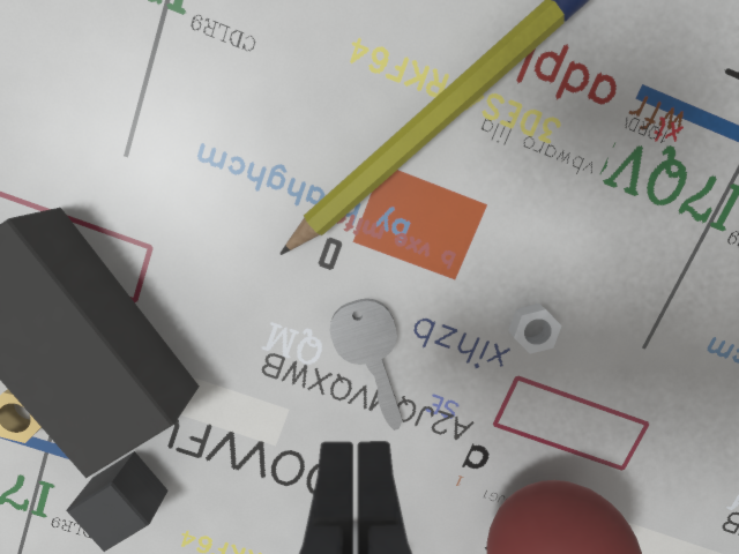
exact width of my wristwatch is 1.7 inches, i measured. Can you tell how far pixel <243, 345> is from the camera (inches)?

It's about 8.5 inches away.

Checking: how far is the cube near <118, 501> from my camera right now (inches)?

Roughly 8.1 inches from the viewpoint.

